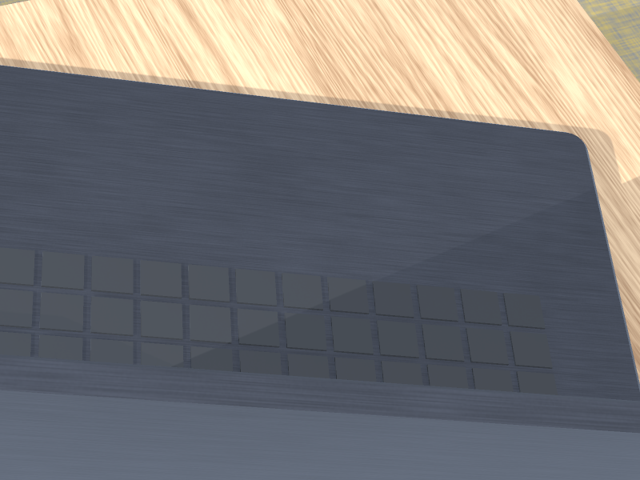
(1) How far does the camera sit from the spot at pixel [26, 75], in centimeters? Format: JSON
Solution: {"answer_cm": 64.7}
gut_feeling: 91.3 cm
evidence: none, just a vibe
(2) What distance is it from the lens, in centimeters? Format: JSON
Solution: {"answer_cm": 64.7}
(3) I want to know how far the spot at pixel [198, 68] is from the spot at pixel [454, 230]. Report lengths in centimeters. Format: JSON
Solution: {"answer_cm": 13.7}
